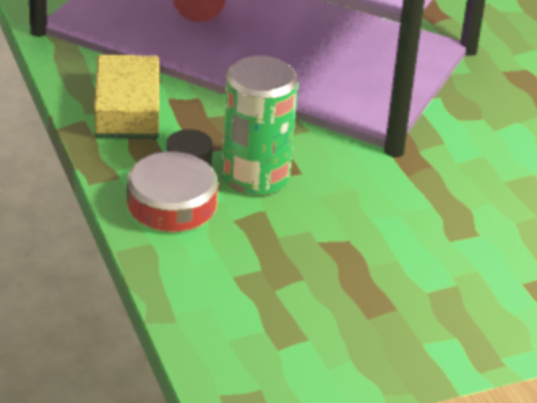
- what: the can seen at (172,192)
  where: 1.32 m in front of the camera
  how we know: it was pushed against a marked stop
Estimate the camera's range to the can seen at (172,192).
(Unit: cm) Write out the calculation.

Distance ≈ 132.0 cm, as given
No estimate is needed, so the answer is 132.0 cm.
